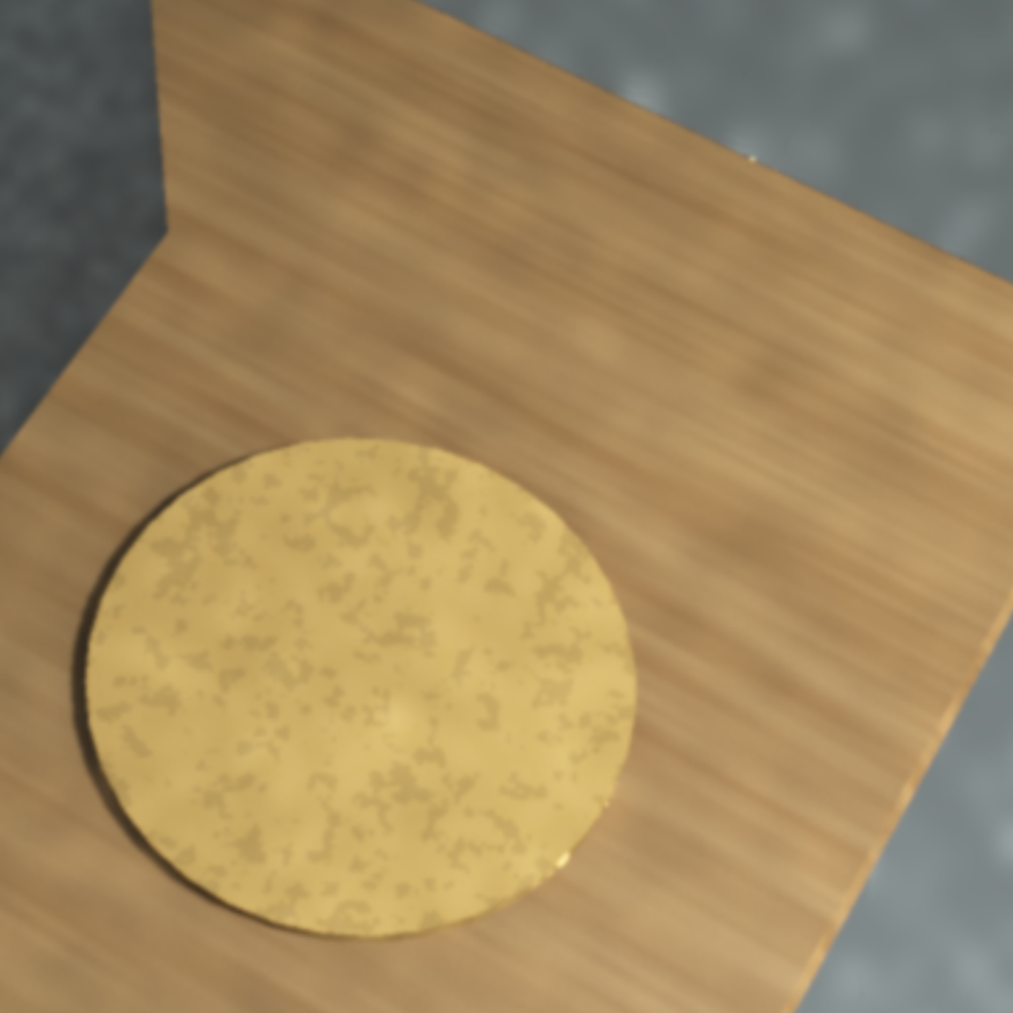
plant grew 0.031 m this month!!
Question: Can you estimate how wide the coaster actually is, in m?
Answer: 0.097 m

